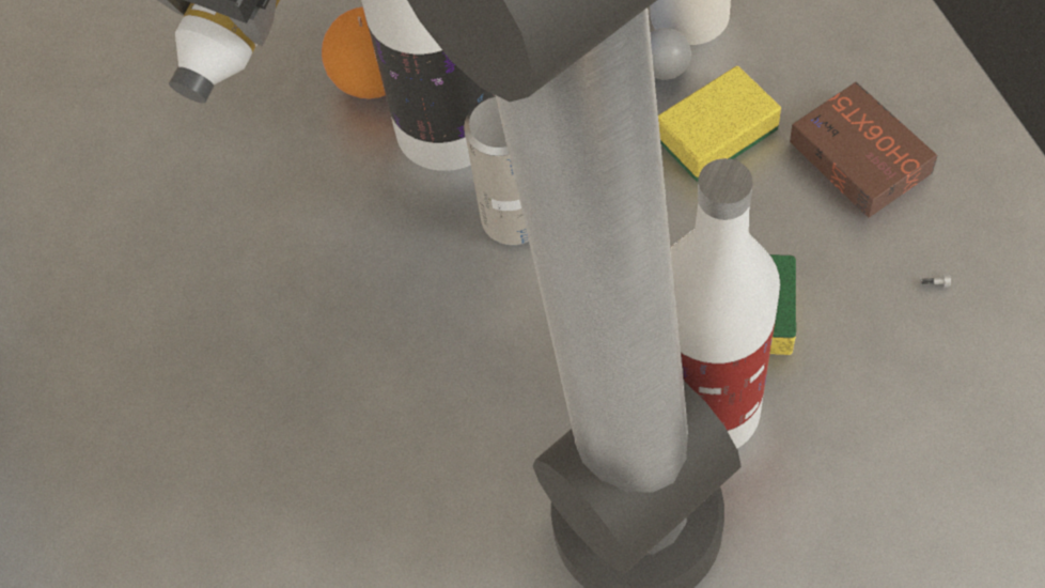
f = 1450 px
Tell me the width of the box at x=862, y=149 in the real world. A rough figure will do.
10 centimetres
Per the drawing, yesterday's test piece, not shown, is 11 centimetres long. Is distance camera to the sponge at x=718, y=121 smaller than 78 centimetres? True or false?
False
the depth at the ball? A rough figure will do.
119 centimetres
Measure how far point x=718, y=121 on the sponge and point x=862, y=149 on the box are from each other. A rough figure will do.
11 centimetres
